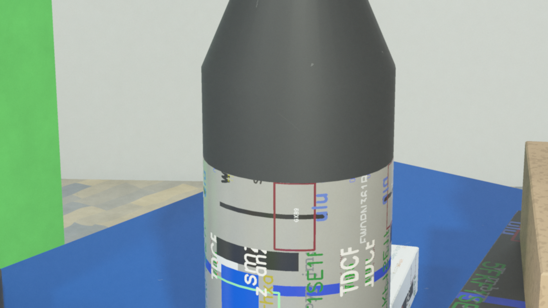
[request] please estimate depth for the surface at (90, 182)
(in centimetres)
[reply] Roughly 318.8 cm.
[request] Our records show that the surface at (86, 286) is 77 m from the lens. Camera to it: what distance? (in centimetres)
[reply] That 77 m doesn't fit this picture. I'd estimate 77.2 cm.
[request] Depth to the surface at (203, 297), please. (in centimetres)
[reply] Roughly 75.6 cm.
